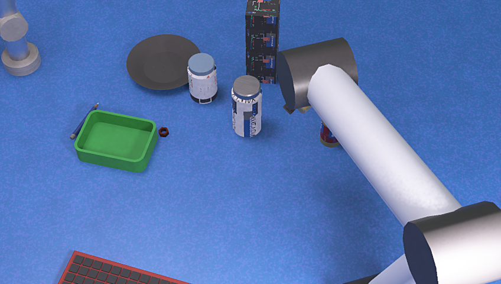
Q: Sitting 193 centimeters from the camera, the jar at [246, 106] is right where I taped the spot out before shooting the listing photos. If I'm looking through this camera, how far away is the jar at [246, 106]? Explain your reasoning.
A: Distance ≈ 193.0 cm (given)
Answer: 193.0 cm
